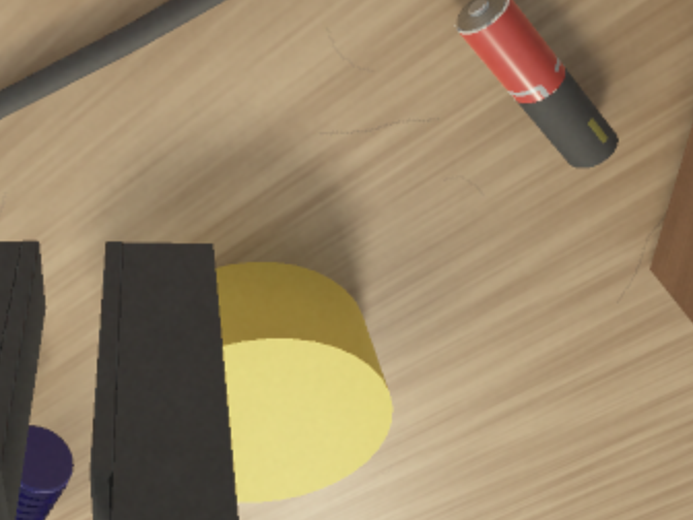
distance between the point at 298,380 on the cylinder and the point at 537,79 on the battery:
3.1 inches.
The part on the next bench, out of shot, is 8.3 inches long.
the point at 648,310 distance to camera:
9.1 inches.
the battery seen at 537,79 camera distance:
6.4 inches.
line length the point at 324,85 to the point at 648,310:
4.4 inches.
